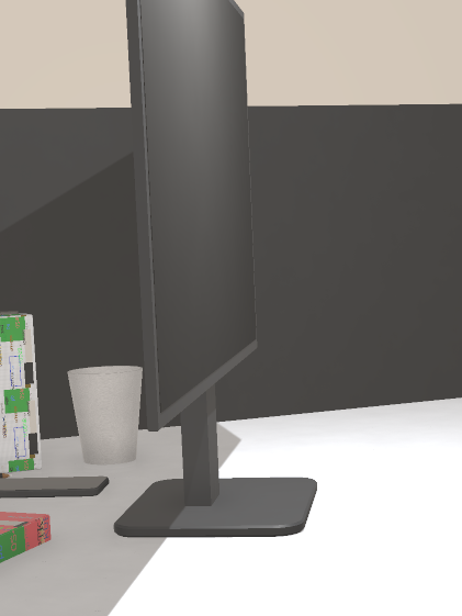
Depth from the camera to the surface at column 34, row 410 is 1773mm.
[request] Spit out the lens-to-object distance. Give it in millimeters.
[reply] 1773
